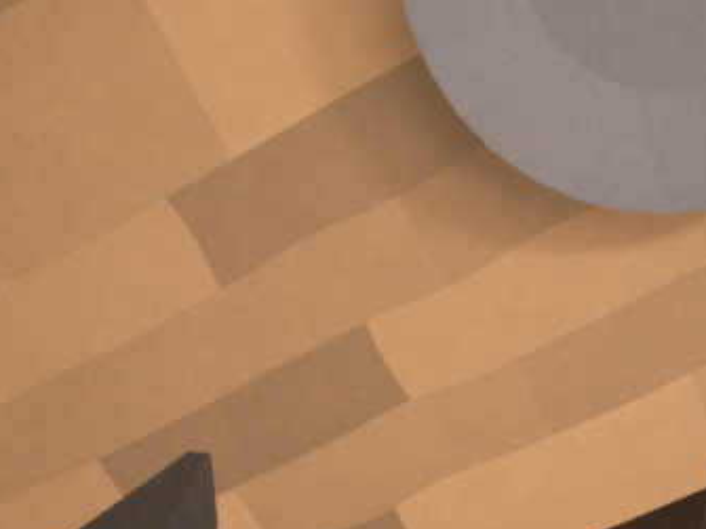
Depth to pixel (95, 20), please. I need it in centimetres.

33.4

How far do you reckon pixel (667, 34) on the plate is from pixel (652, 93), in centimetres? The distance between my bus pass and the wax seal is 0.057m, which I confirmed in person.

2.5

